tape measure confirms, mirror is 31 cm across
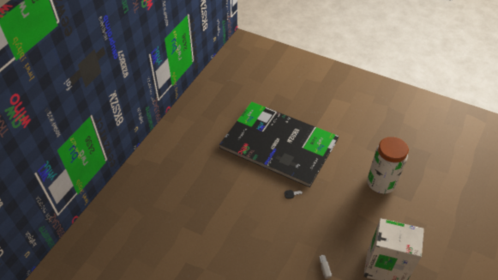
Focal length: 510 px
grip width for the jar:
6.3 cm
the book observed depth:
122.8 cm
